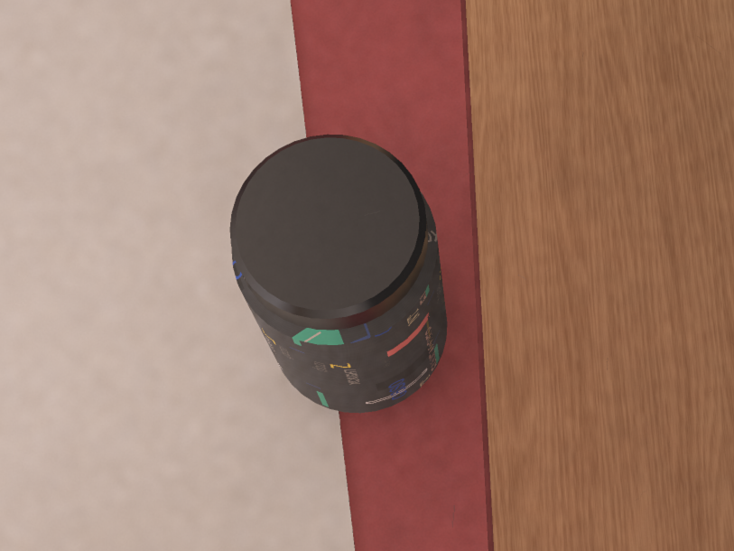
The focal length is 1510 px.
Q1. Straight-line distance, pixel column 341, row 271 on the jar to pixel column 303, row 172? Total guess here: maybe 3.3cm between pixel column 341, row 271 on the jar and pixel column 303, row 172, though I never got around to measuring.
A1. Approx. 3.4cm.

